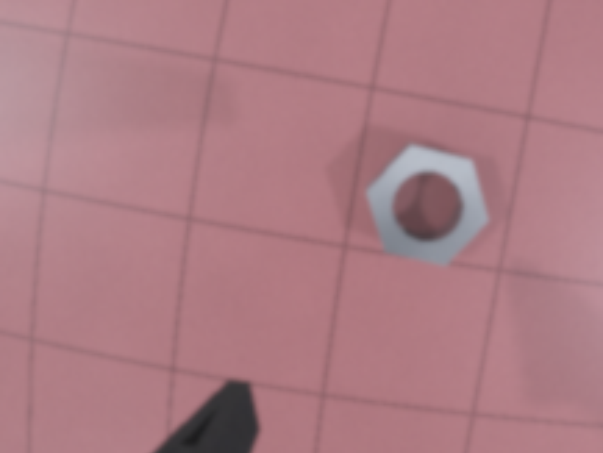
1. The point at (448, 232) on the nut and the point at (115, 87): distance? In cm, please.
11.3 centimeters
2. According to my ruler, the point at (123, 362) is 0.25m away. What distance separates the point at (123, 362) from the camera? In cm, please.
25 centimeters
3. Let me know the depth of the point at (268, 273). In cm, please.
24.3 centimeters
